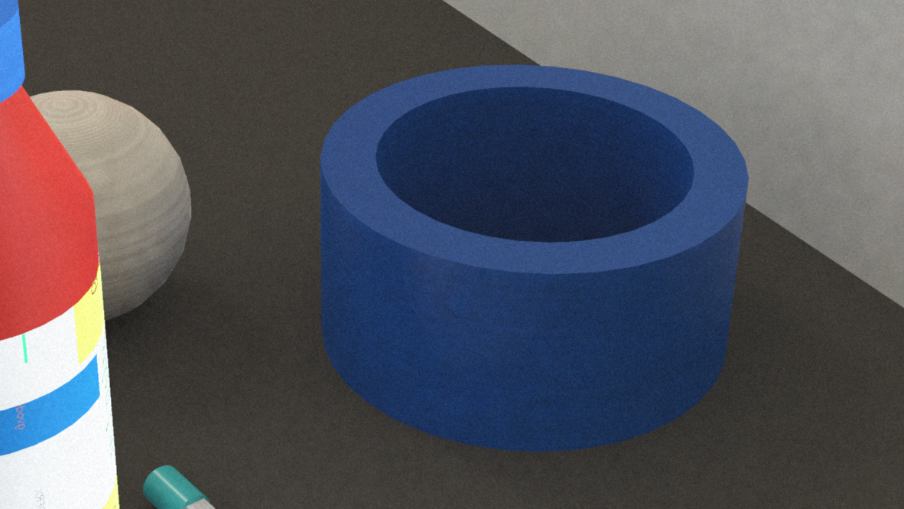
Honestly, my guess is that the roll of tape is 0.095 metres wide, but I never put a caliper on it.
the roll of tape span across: 0.097 metres
